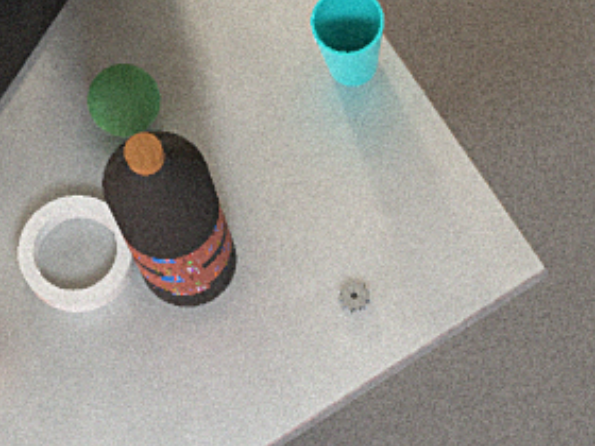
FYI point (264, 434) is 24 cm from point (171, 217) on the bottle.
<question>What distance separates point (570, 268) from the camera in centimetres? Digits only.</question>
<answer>238</answer>
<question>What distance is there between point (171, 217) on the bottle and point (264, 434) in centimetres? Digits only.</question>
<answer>24</answer>
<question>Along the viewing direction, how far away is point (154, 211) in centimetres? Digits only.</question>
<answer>164</answer>
